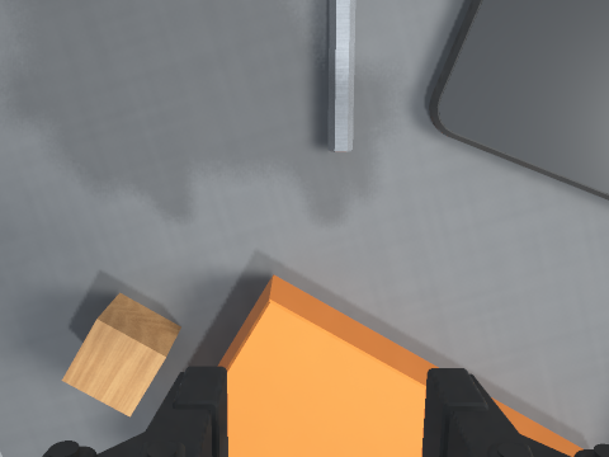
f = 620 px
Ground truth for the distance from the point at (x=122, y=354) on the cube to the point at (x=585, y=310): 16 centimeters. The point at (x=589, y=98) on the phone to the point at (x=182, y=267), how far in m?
It comes to 0.145 m.
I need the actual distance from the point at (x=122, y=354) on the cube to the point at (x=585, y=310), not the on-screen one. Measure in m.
It comes to 0.16 m.
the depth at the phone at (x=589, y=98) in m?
The camera is 0.196 m from the phone at (x=589, y=98).
